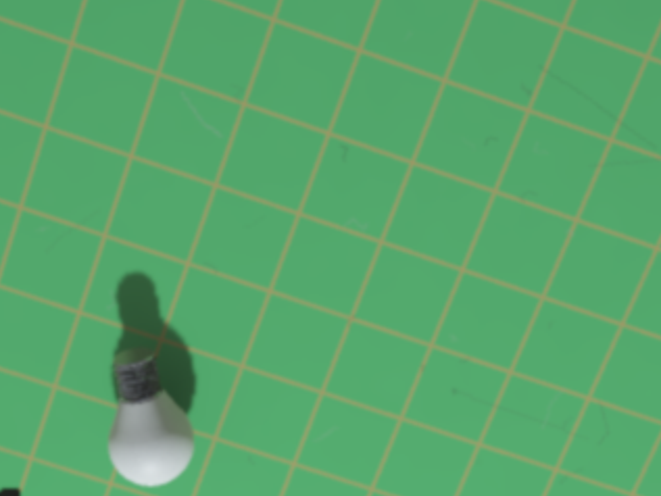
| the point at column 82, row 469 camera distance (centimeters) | 37.8 |
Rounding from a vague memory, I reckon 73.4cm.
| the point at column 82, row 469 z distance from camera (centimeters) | 37.8 |
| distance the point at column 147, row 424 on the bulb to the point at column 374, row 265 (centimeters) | 7.7 |
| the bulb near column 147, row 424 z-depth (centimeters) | 35.1 |
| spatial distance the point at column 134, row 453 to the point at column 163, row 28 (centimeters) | 11.6 |
